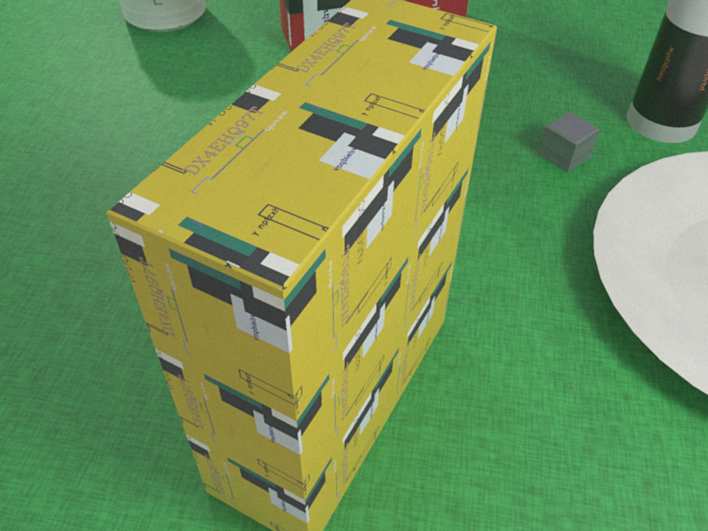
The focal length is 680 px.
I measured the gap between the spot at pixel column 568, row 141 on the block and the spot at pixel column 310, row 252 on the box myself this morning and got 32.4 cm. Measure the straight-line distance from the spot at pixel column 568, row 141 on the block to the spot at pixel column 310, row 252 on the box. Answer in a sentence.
The stated value is 32.4 cm.

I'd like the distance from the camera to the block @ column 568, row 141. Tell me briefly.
Depth: 44.4 cm.

